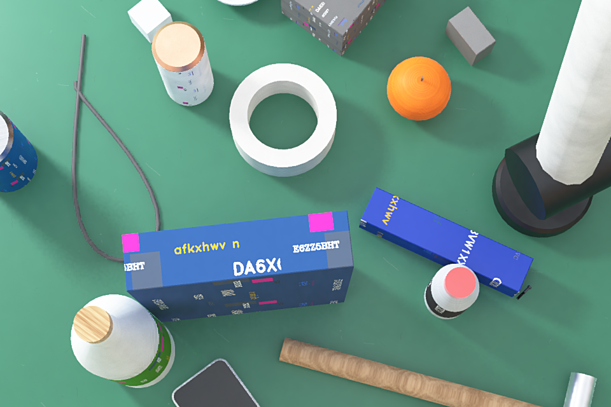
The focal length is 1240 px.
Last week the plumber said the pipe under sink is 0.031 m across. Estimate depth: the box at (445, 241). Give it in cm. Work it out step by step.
True span ≈ 17.9 cm
Edge pixels: (366, 207), (524, 278)
Apparent span = √((524 - 366)² + (278 - 207)²) = 173 px
Distance = focal length × true span / apparent span = 1240 × 17.9 / 173 = 128.3 cm
